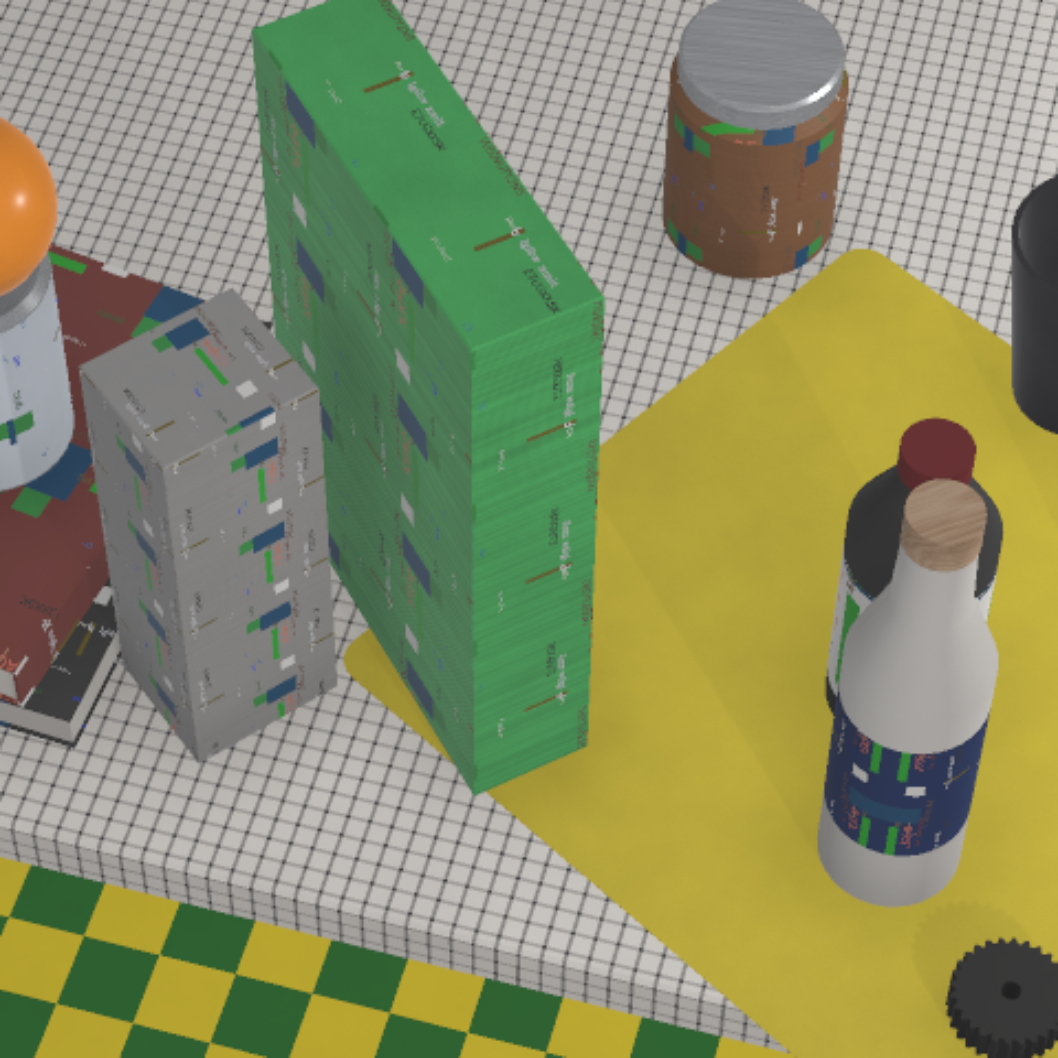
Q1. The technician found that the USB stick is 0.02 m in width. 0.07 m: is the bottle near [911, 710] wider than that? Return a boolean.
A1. false

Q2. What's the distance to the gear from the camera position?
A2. around 1.4 m

